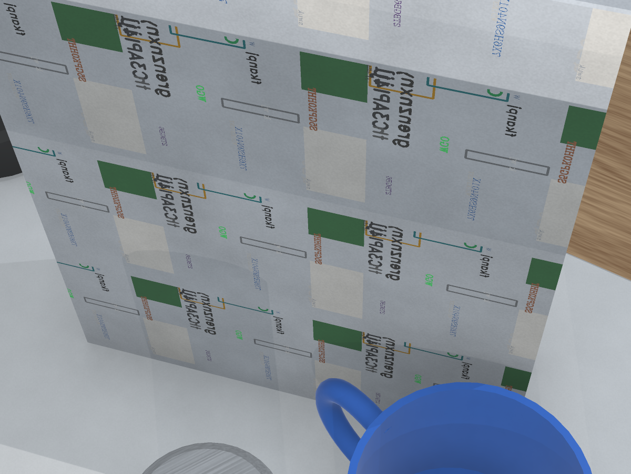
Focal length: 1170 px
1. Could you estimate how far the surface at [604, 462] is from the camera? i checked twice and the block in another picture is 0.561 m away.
0.518 m
